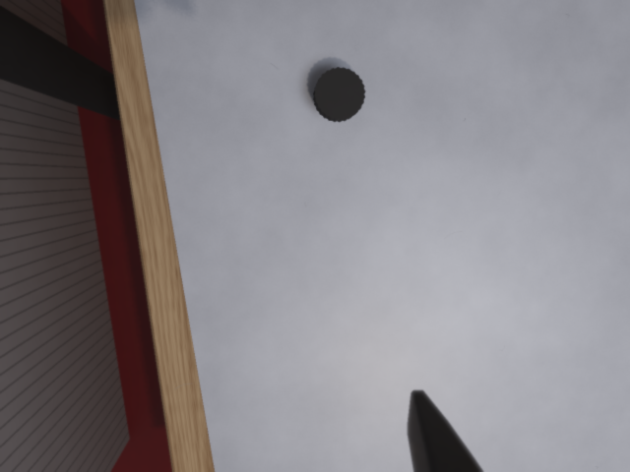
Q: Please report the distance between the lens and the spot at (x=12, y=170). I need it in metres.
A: About 0.854 meters.
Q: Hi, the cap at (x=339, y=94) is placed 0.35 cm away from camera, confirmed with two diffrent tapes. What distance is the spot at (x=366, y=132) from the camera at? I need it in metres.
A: It's about 0.368 meters away.
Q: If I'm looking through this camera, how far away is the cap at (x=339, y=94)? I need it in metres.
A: It looks closer to 0.347 meters, so I'd double-check that 0.35 cm.
